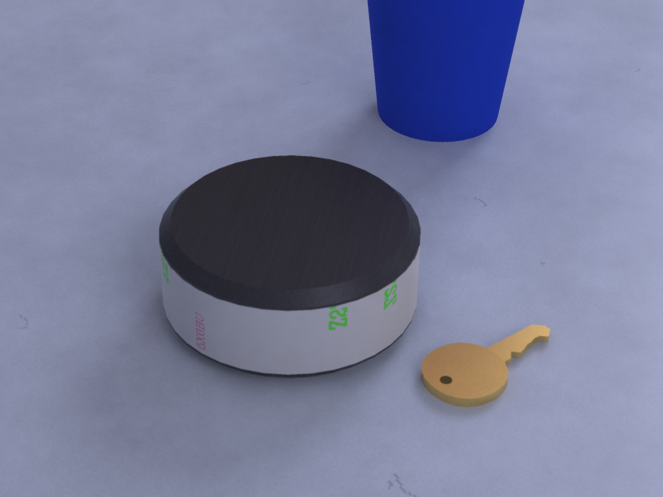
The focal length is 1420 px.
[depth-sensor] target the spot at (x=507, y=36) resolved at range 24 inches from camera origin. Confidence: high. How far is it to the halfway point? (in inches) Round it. 12 inches
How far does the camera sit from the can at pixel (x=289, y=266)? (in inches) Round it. 19 inches
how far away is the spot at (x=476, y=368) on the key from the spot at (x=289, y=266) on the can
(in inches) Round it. 3 inches
